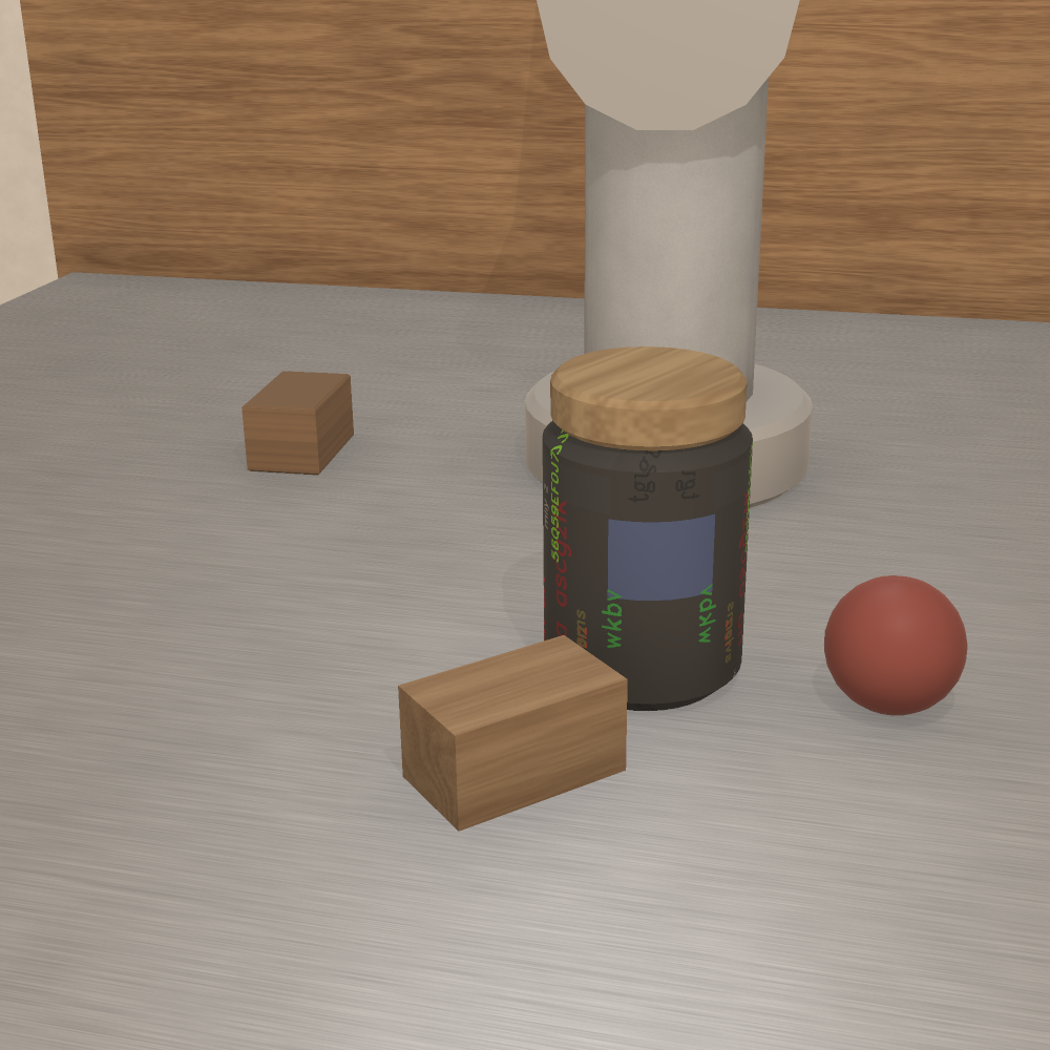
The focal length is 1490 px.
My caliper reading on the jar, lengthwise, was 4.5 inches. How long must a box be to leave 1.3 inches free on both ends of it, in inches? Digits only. 7.1
